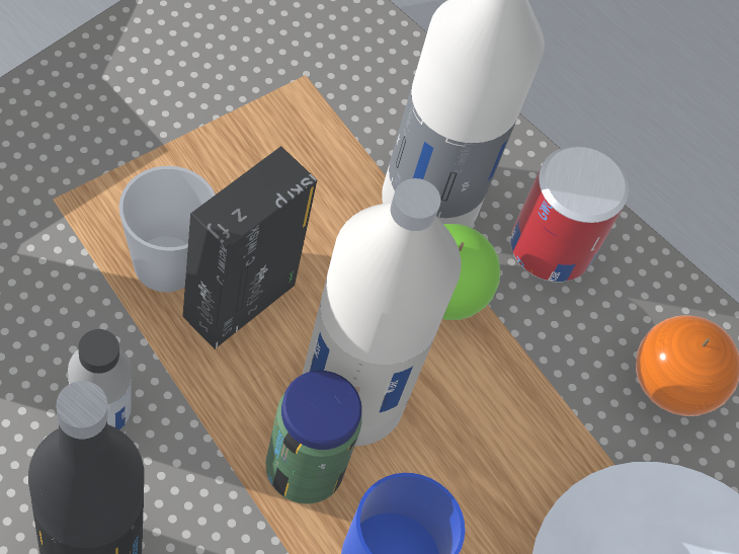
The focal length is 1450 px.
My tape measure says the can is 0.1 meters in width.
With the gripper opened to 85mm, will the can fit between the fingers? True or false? false
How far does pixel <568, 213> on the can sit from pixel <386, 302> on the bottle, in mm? 376
